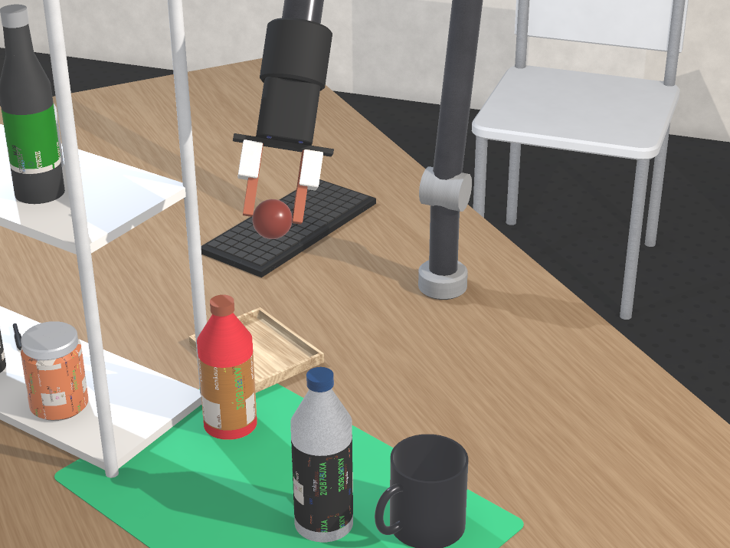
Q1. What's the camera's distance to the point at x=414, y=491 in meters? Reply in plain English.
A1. The point at x=414, y=491 sits 1.49 m from the camera.

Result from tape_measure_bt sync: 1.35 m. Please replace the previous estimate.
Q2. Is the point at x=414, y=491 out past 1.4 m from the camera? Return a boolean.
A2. False

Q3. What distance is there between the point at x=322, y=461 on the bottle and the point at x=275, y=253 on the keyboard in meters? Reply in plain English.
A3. The segment joining the point at x=322, y=461 on the bottle and the point at x=275, y=253 on the keyboard has a length of 0.6 m.

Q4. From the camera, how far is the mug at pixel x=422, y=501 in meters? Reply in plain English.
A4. The camera sees the mug at pixel x=422, y=501 at a depth of 1.35 m.

